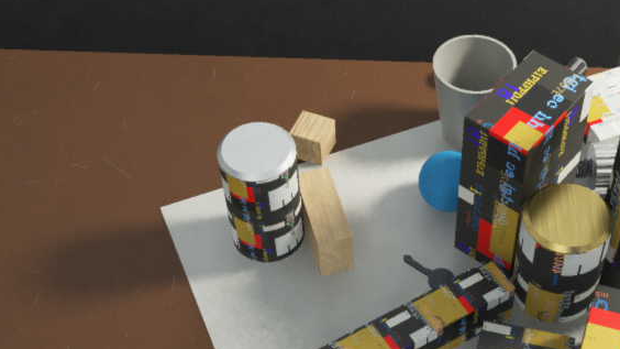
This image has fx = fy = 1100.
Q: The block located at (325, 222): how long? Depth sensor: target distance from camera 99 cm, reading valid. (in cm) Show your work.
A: Distance ~ 99.0 cm (given)
Edges: (309, 171), (341, 271)
Size in the image = sqrt((341 - 309)**2 + (271 - 171)**2) = 105 px
True size = distance * size in the image / focal length = 99.0 * 105 / 1100 = 9.4 cm
